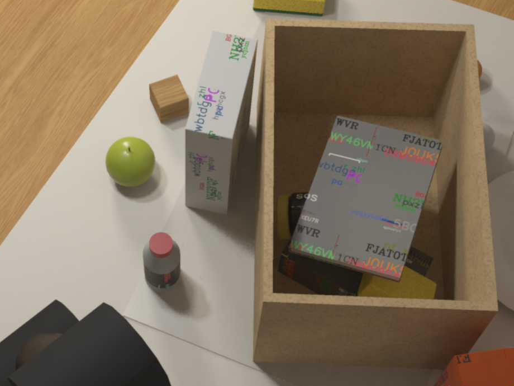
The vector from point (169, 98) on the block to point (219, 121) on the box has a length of 0.23 metres.
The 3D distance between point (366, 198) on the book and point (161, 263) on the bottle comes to 0.27 metres.
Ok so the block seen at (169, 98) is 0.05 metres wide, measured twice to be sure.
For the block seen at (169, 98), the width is 0.05 metres.
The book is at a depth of 1.44 metres.
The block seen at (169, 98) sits 1.64 metres from the camera.
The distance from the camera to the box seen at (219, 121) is 1.42 metres.
